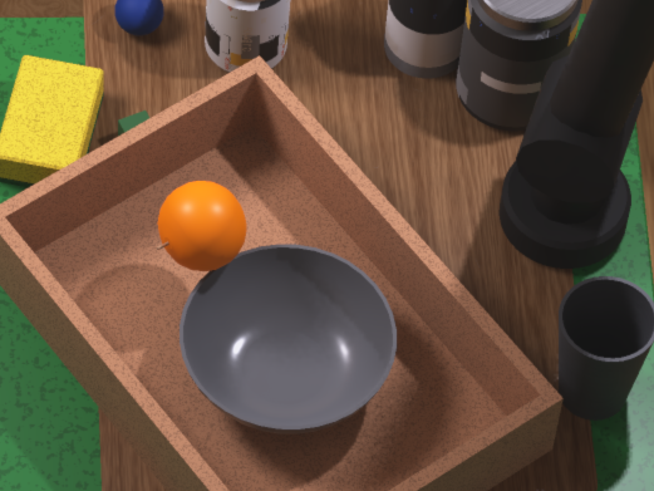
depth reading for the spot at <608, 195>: 2.77 m.
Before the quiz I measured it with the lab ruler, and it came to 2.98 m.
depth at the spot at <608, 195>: 2.98 m.
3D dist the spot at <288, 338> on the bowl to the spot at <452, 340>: 0.14 m.
